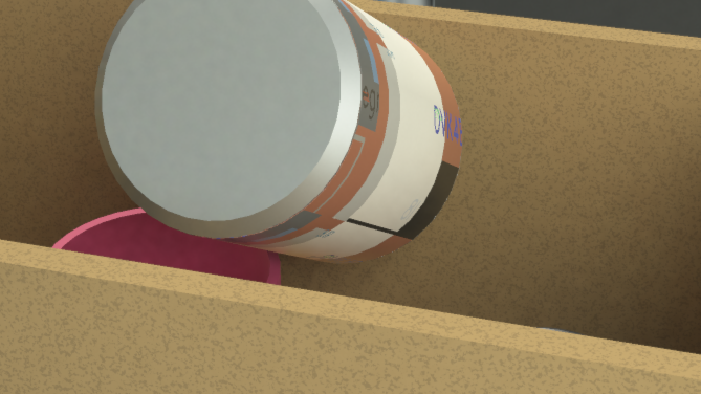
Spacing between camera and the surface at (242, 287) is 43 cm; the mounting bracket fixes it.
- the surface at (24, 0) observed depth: 63.1 cm
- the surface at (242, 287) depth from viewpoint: 43 cm
